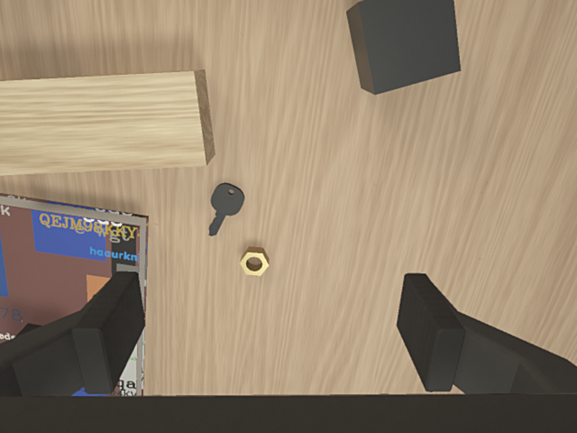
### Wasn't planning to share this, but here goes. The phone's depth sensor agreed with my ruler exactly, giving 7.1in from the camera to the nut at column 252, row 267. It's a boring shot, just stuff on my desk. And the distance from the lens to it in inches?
7.1

